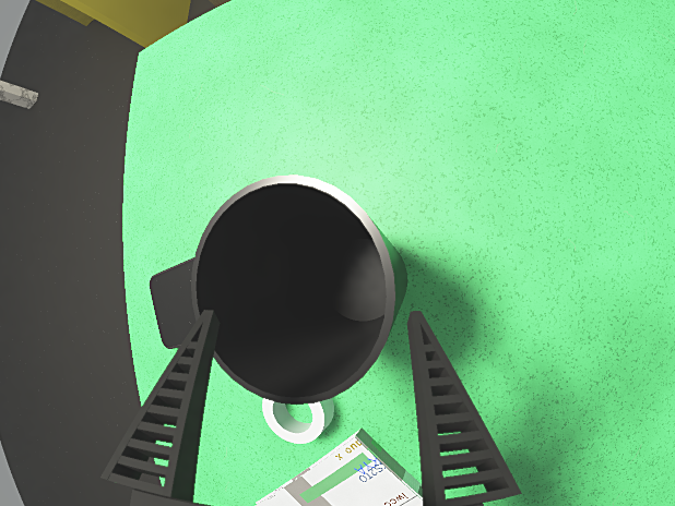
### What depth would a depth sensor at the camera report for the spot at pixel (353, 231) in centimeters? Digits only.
21

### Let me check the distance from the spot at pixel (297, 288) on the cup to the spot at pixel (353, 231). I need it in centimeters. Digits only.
4.8

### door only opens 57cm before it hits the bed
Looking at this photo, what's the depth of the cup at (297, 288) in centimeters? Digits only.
21.2

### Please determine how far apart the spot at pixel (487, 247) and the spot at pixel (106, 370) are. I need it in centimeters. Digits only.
162.8

